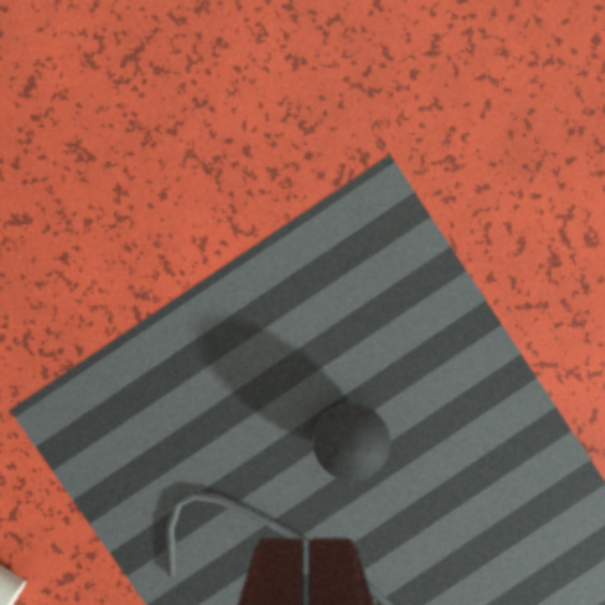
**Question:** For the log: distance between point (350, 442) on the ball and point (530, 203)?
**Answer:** Around 17.7cm.

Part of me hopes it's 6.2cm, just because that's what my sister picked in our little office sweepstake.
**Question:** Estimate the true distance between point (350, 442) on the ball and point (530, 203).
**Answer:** The distance is about 17.7cm.

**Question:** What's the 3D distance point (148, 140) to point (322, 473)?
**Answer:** Around 22cm.

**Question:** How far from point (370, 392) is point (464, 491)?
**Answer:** I'd say 8.2cm.

